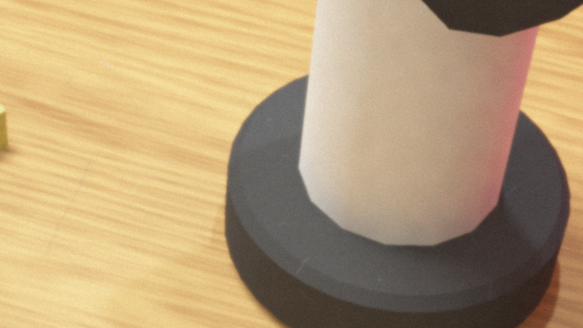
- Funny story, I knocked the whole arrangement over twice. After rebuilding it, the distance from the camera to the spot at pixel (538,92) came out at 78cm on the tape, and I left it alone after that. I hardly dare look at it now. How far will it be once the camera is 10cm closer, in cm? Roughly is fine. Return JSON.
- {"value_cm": 68}
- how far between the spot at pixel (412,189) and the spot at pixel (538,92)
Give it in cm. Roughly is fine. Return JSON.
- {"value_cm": 17}
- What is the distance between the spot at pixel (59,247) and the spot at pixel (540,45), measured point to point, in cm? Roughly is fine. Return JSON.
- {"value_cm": 26}
